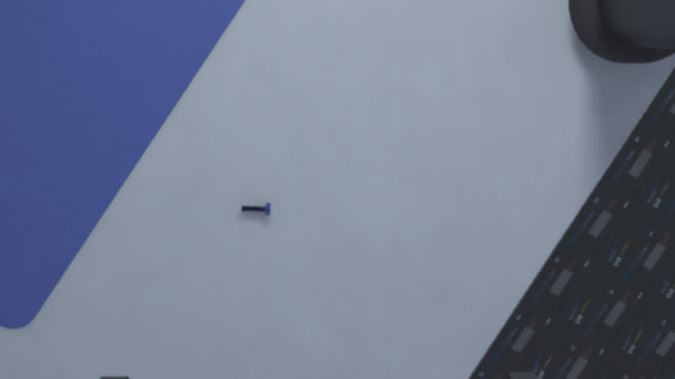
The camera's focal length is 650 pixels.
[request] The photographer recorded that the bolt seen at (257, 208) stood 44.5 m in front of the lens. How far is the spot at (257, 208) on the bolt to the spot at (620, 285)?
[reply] 133.1 centimetres
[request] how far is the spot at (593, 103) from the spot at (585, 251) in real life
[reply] 114.5 centimetres
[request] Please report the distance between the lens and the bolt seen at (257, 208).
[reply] It looks closer to 44.5 centimetres, so I'd double-check that 44.5 m.
